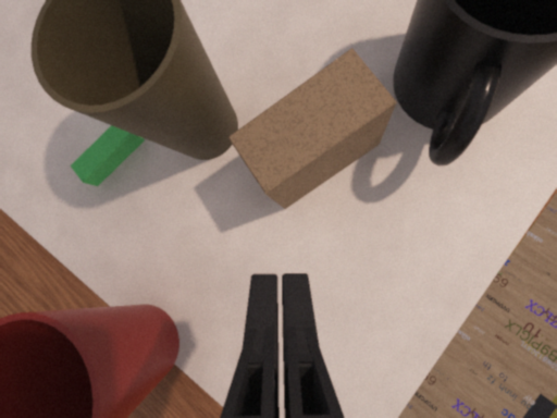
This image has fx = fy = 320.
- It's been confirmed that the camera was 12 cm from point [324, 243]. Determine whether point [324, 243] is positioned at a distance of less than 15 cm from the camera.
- Yes
